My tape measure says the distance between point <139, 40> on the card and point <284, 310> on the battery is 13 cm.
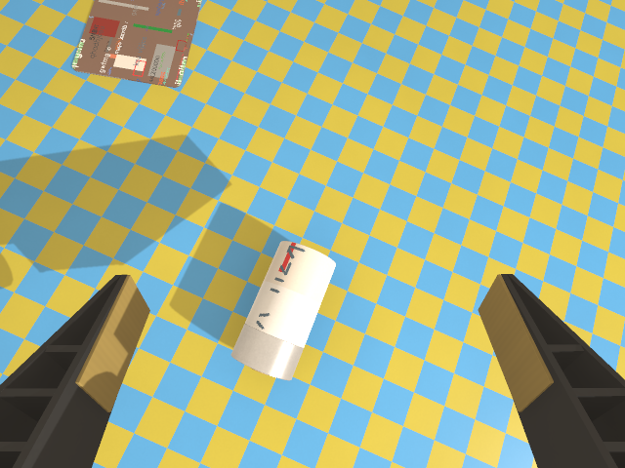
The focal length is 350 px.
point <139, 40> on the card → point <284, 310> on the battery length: 13 cm
